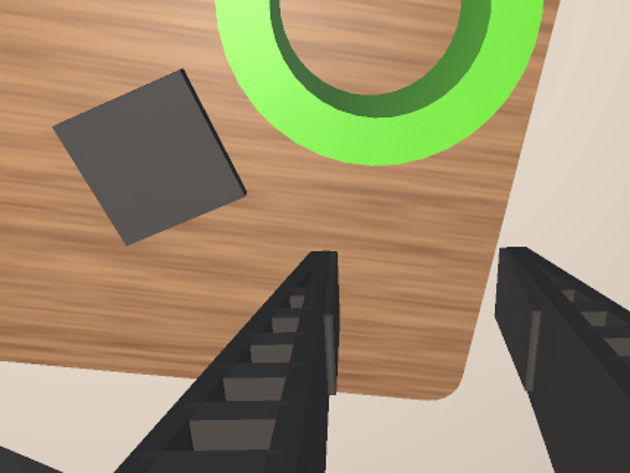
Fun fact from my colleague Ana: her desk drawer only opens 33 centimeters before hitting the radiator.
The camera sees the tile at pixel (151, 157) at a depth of 26 centimeters.
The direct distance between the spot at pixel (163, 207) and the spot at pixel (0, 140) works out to 8 centimeters.
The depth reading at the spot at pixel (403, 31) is 24 centimeters.
